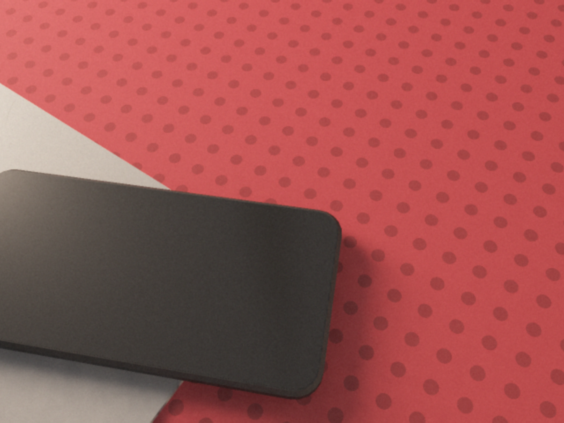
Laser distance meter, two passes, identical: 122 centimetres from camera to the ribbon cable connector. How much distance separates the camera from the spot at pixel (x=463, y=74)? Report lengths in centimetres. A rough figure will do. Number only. 25
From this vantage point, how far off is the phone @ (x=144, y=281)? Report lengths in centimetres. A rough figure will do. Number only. 19
